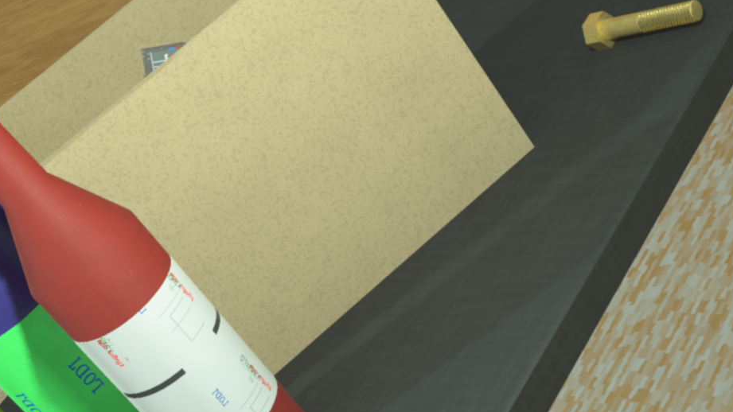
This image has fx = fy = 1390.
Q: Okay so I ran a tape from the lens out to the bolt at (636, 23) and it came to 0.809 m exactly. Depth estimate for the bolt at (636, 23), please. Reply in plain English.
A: The camera sees the bolt at (636, 23) at a depth of 0.809 m.
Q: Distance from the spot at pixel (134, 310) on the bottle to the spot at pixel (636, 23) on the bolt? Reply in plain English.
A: Straight-line distance, the spot at pixel (636, 23) on the bolt to the spot at pixel (134, 310) on the bottle: 0.351 m.
